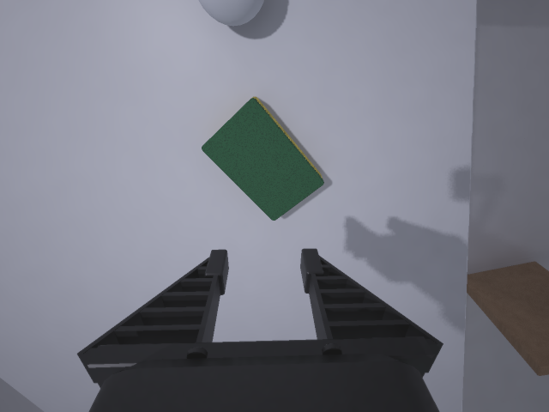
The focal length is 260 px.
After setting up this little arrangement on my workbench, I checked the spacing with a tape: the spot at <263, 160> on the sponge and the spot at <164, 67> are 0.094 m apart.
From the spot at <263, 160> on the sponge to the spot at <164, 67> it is 0.094 m.
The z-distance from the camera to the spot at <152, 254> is 0.255 m.
